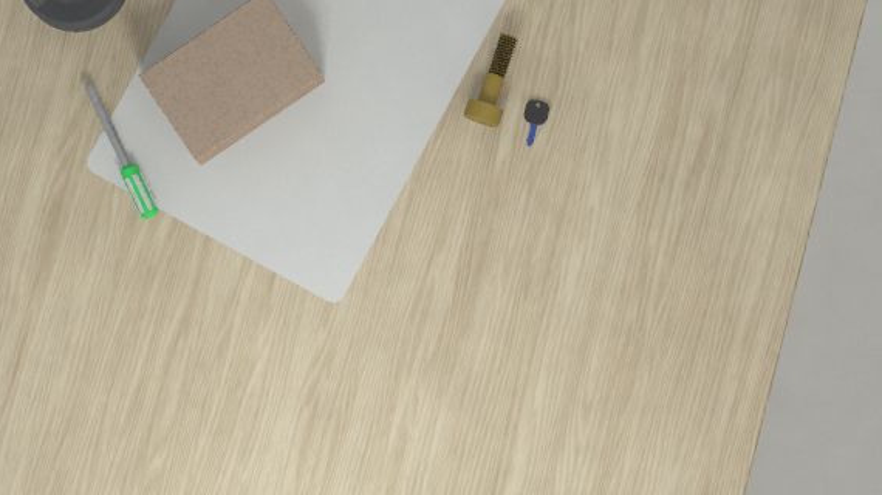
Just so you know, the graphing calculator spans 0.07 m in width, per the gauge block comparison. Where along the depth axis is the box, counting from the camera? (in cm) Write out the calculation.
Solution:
Actual span ≈ 12.2 cm
Opposite edges: (168, 121), (294, 36)
Span in pixels = √((294 − 168)² + (121 − 36)²) = 152 px
Focal length ≈ 2090 px
Depth = focal length × actual span ÷ span in pixels = 2090 × 12.2 ÷ 152 = 167.8 cm
